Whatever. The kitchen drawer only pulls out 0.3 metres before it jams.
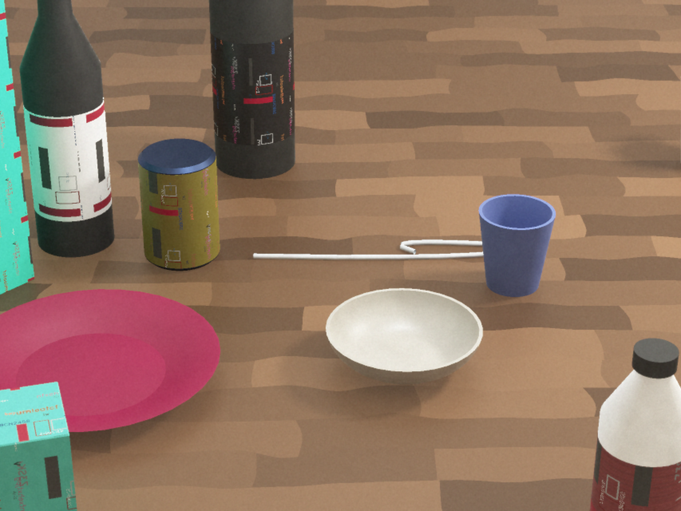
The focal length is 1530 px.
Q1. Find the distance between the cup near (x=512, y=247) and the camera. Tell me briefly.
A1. About 1.4 metres from the camera.

